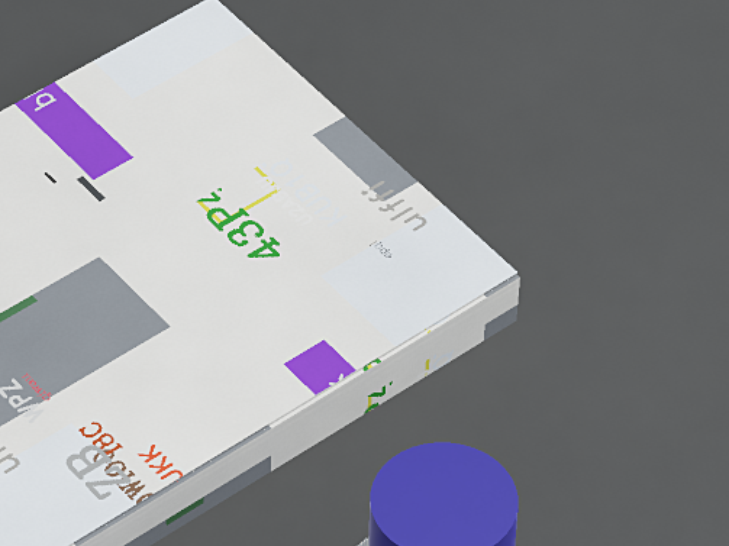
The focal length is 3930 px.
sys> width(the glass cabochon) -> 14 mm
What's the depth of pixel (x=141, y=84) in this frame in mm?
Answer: roughly 1064 mm
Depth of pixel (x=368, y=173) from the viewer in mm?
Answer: roughly 1045 mm
